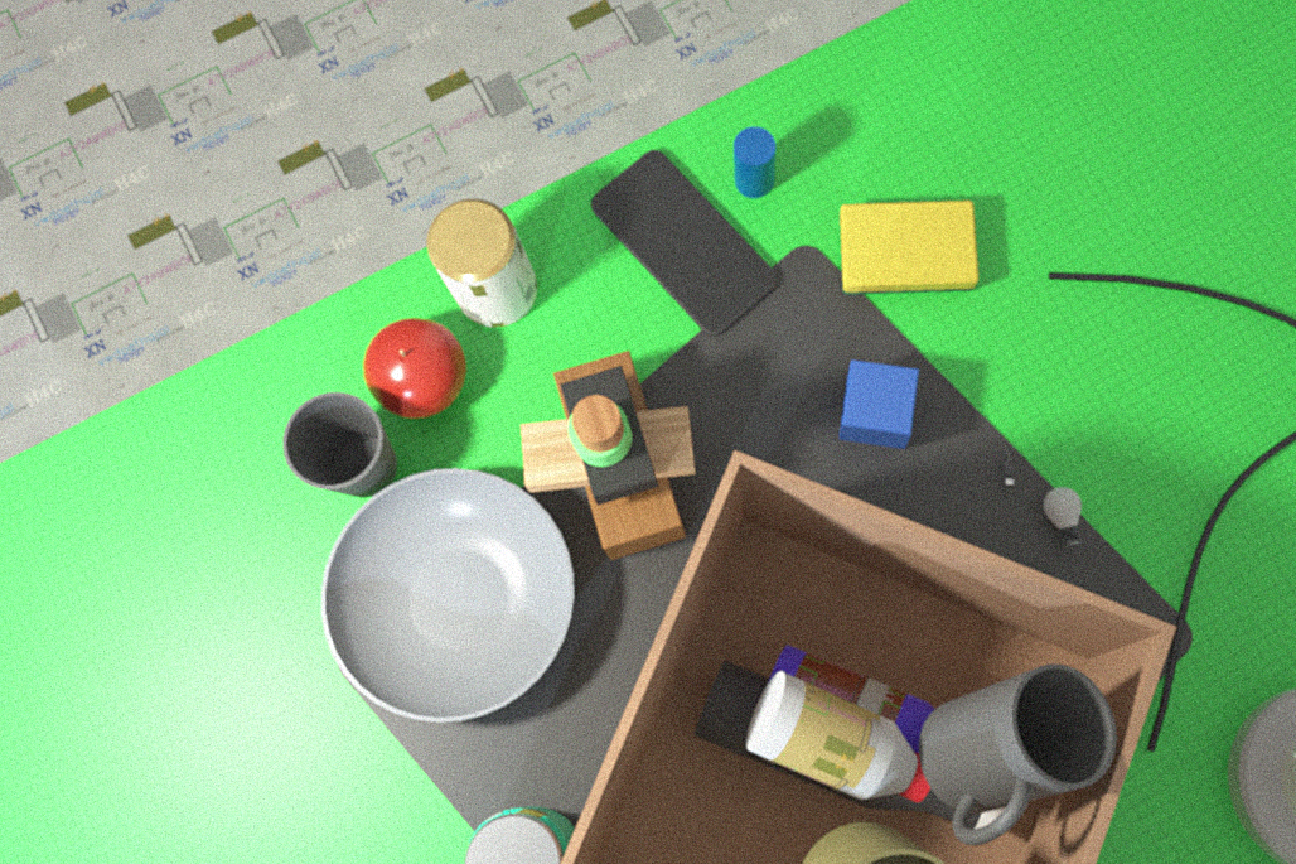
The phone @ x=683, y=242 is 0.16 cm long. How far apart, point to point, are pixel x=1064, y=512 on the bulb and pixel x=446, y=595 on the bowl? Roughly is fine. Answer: about 0.48 metres
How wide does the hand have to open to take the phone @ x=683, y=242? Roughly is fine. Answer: about 0.08 metres
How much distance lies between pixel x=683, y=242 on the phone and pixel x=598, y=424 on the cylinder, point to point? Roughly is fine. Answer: about 0.27 metres
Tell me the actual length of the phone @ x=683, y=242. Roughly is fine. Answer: That 0.16 cm doesn't fit this picture. I'd estimate 0.16 metres.
